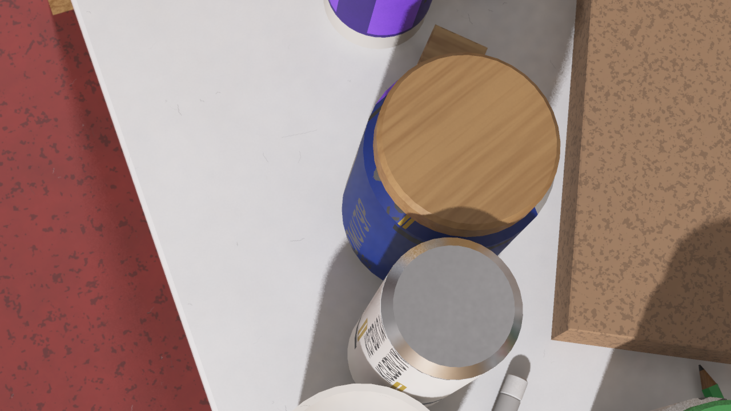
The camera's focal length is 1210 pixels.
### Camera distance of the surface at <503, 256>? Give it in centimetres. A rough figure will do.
59

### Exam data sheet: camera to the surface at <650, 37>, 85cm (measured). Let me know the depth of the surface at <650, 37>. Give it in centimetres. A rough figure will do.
85

